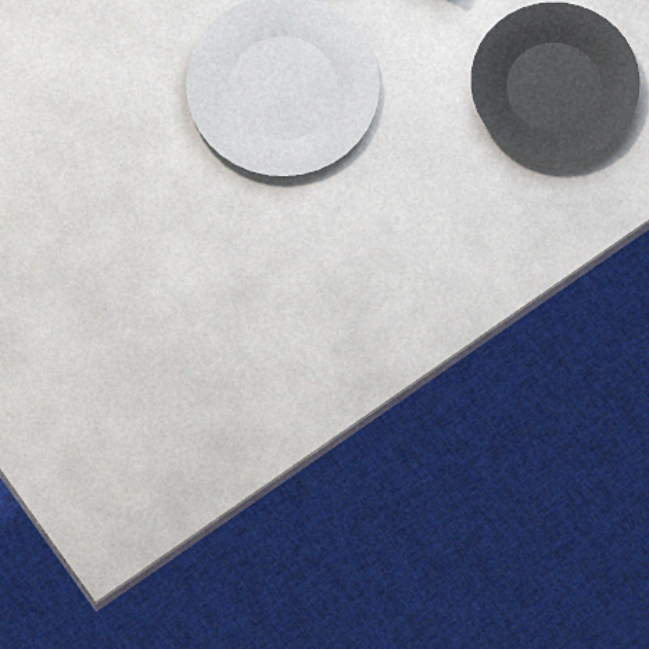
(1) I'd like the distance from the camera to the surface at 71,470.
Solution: Around 4.09 m.
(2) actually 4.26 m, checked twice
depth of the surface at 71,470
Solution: 4.26 m.
